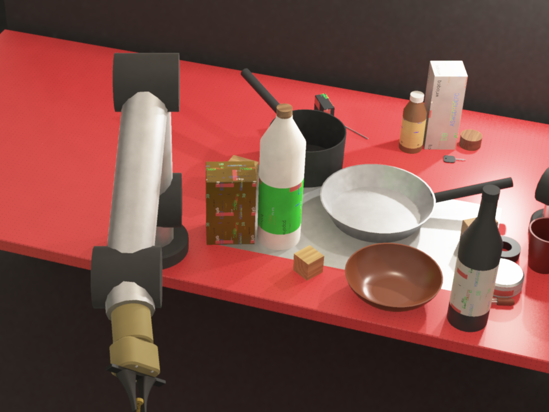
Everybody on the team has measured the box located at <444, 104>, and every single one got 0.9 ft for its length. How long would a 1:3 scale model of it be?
0.3 ft
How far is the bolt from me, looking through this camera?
7.8 ft
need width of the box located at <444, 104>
0.4 ft
